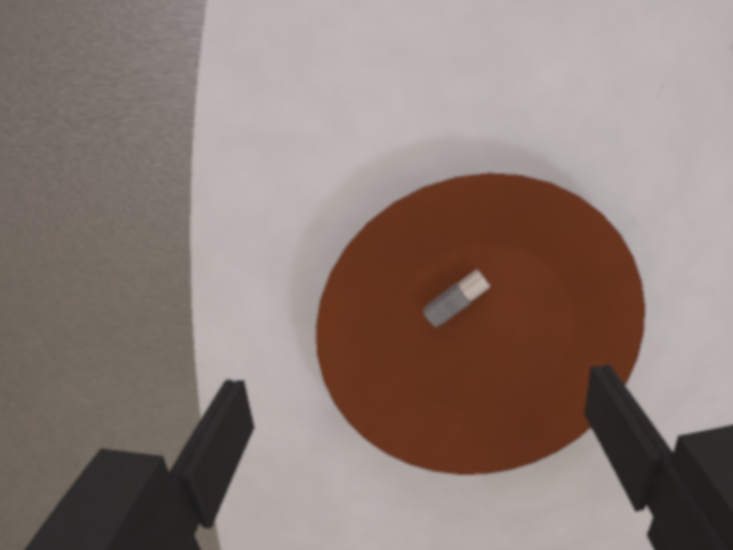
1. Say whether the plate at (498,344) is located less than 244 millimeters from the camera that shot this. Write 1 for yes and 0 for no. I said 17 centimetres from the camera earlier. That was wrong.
0
